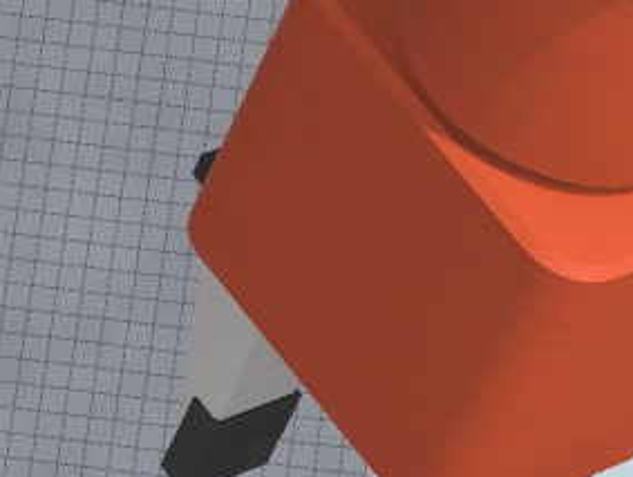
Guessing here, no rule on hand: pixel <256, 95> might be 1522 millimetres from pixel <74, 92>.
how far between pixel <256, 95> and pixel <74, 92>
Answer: 1327 millimetres
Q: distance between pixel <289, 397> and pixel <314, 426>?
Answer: 1215 millimetres
